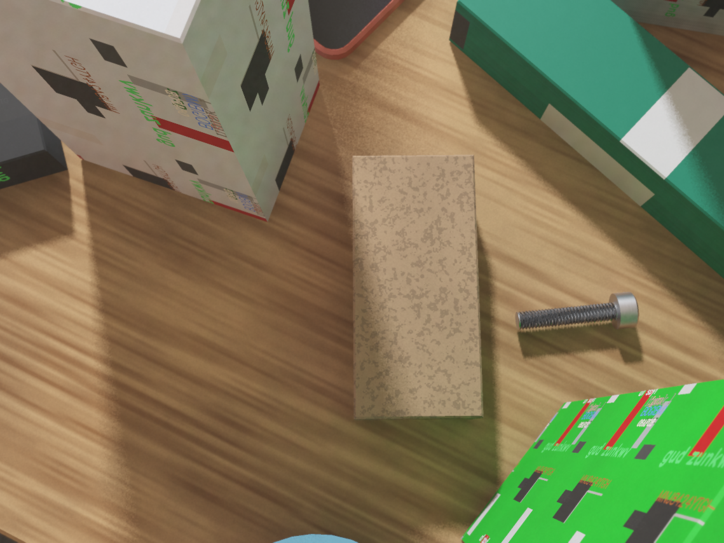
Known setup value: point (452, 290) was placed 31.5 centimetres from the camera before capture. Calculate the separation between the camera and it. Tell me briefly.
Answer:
That's 31.5 centimetres.
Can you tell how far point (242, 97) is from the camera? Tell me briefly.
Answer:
That's 25.5 centimetres.
